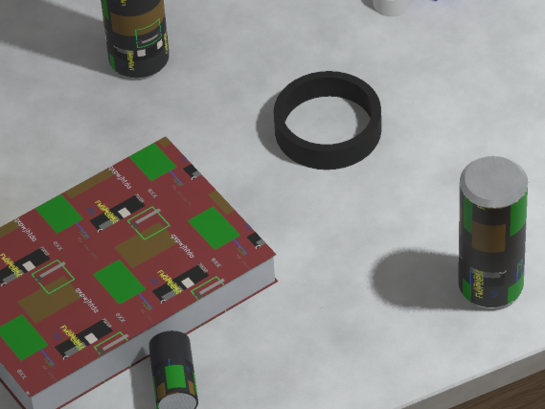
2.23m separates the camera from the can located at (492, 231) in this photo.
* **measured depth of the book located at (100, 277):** 2.31m.
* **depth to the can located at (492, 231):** 2.23m.
